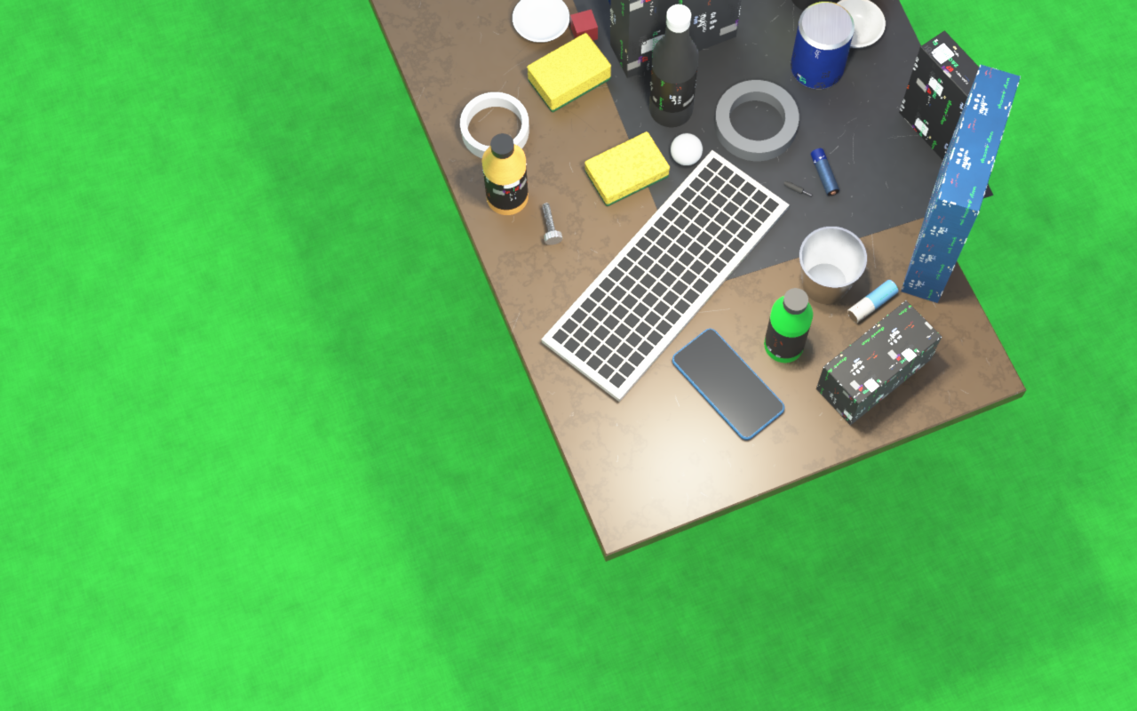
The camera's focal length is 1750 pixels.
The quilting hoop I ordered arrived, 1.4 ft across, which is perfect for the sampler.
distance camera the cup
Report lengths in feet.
about 7.6 ft
